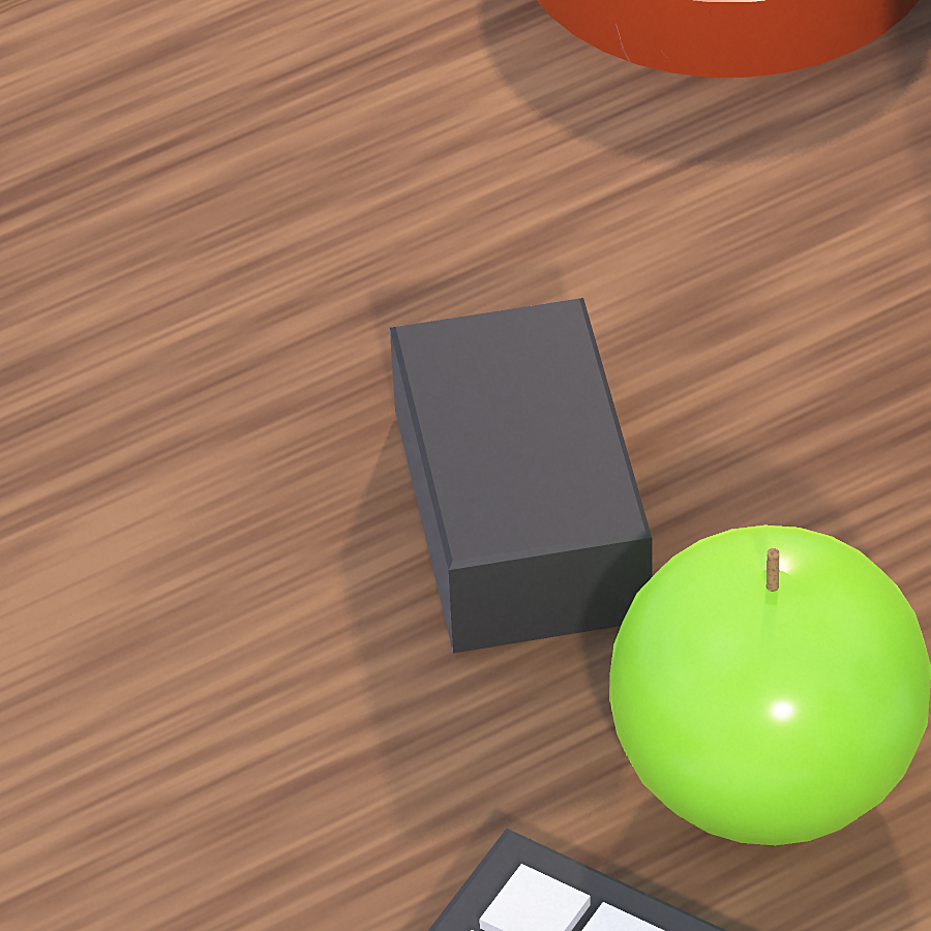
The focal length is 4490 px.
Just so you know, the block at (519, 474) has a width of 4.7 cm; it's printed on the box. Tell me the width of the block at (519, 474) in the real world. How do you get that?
Physical size = 4.7 cm (from the question)
There's nothing to calculate: the width is 4.7 cm.
